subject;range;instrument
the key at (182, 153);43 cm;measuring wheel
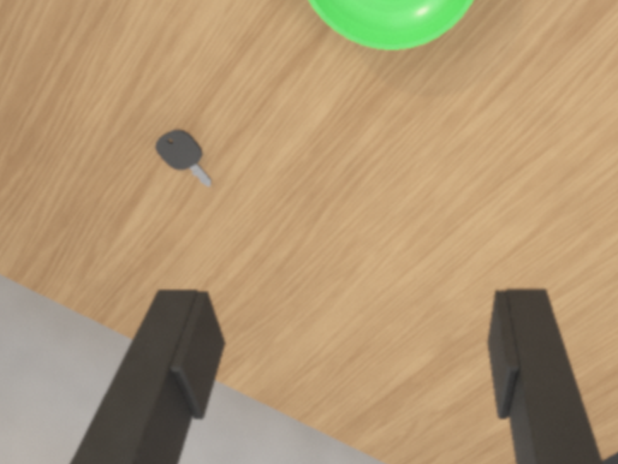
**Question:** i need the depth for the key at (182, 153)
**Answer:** 43 cm

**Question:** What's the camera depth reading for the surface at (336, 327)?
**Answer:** 52.4 cm

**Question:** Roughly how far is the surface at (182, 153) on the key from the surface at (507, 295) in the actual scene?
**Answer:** 35.4 cm

